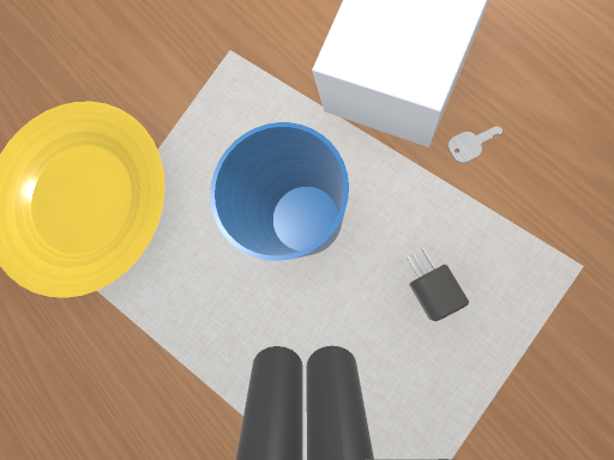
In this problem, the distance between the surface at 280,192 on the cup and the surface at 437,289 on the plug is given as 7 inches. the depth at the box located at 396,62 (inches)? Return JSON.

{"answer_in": 14}

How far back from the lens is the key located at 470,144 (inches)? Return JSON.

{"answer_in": 17}

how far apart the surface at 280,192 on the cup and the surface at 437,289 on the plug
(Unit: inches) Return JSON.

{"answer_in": 7}

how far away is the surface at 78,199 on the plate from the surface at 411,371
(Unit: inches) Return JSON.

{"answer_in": 16}

